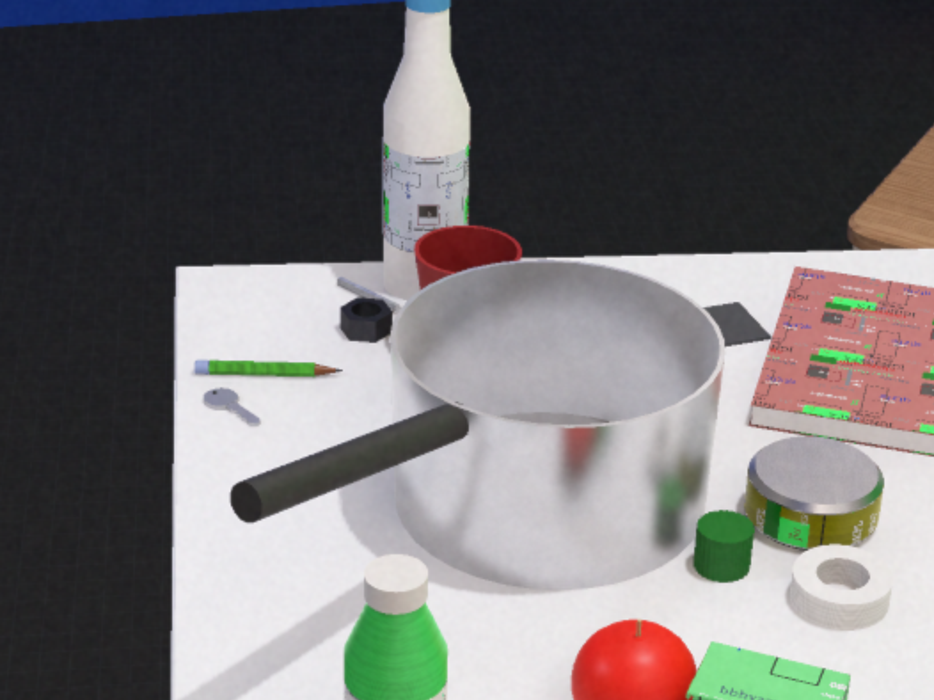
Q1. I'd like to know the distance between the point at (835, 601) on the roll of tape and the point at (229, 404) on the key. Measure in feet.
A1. 1.4 ft

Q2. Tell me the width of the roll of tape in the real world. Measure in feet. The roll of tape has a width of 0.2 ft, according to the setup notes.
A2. 0.2 ft

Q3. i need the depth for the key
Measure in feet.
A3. 4.7 ft

